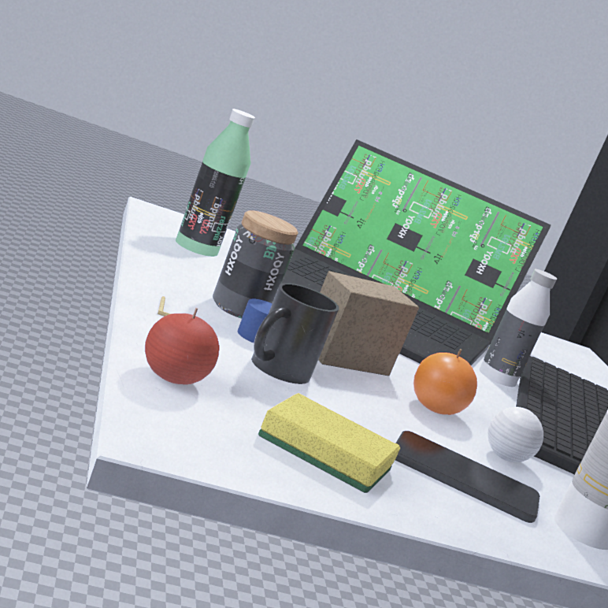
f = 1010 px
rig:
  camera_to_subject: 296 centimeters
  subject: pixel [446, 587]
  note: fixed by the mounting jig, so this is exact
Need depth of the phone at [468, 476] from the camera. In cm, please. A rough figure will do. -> 127 centimeters.
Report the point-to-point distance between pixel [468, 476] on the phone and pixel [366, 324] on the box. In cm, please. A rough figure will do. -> 32 centimeters.
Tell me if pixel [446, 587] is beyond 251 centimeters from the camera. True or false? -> True.
